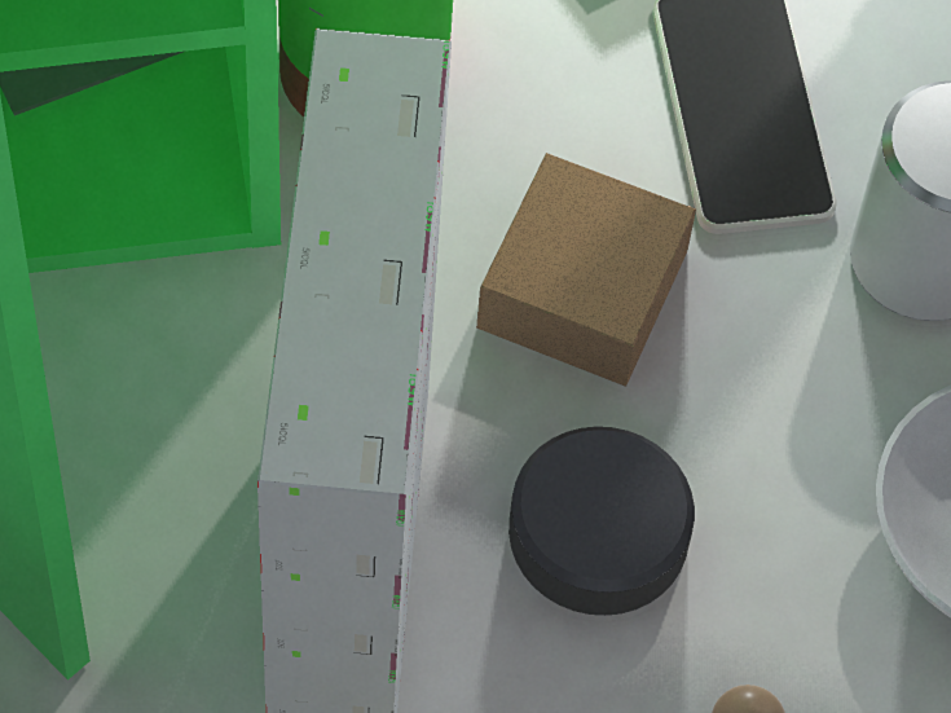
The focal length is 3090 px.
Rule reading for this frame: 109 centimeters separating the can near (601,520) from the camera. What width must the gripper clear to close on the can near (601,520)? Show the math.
Distance = 109.0 cm (given)
Opposite edges: (512, 503), (689, 538)
Span in the image = √((689 - 512)² + (538 - 503)²) = 180 px
True span = distance × span in the image / focal length = 109.0 × 180 / 3090 = 6.3 cm
